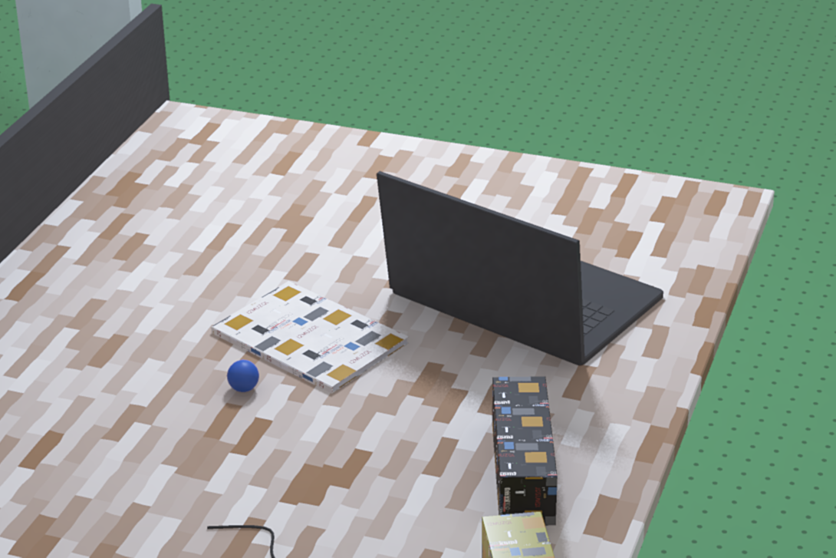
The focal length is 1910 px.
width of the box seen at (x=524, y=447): 0.07 metres
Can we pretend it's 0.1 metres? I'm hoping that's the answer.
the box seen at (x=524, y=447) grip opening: 0.07 metres
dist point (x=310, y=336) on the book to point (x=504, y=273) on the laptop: 0.28 metres
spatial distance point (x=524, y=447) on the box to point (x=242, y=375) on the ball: 0.42 metres
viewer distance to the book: 2.62 metres
